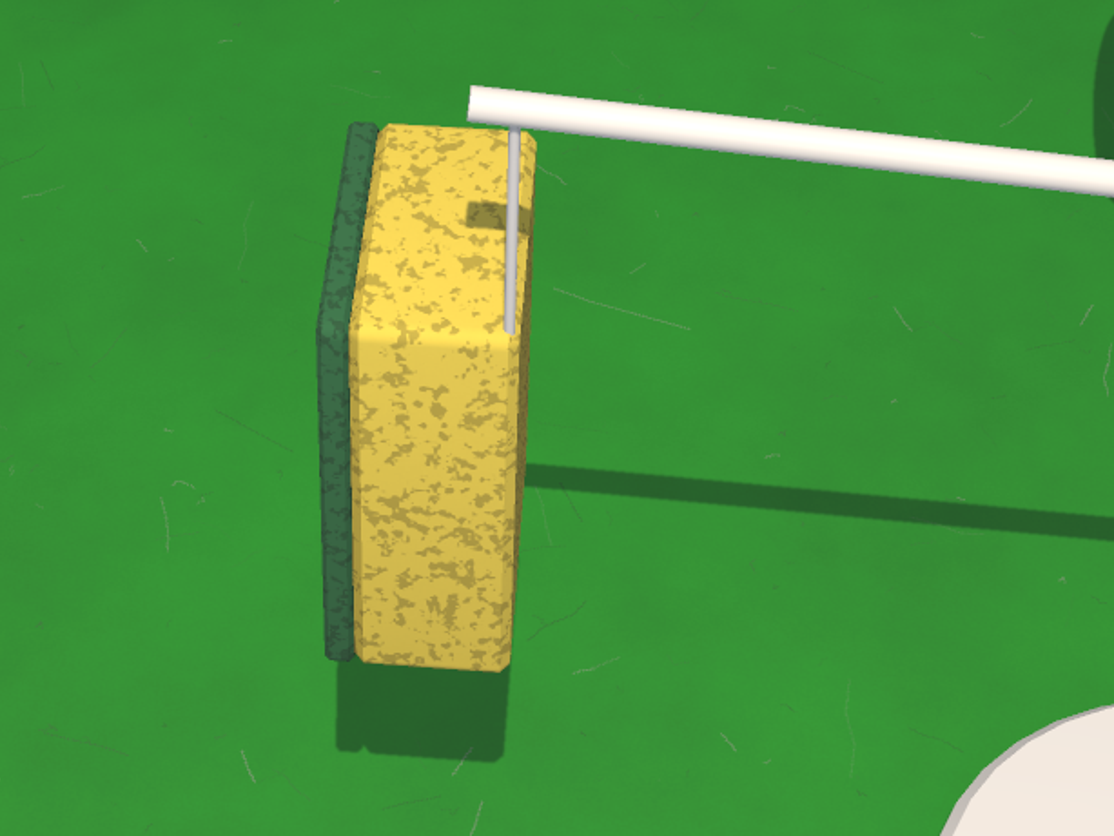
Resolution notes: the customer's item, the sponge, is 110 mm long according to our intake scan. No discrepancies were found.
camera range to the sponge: 564 mm
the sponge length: 110 mm
